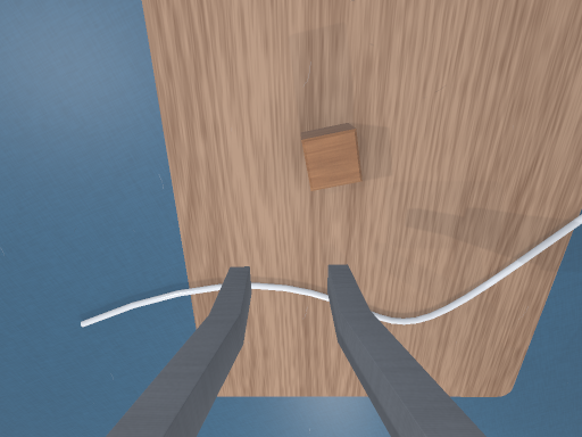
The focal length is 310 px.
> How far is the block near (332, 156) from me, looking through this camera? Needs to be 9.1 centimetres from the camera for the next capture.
18.8 centimetres
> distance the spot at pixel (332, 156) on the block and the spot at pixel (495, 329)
22.9 centimetres
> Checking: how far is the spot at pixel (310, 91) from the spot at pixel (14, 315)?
32 centimetres
